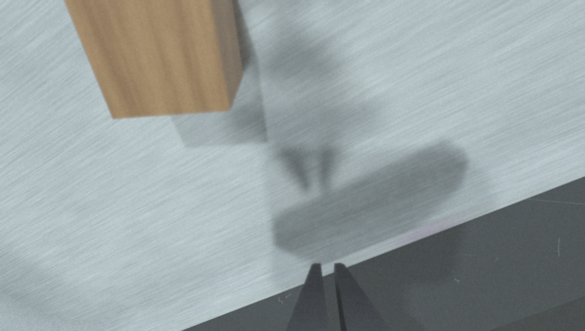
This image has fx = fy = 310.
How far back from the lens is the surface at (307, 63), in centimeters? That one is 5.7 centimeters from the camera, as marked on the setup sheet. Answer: 5.7 centimeters
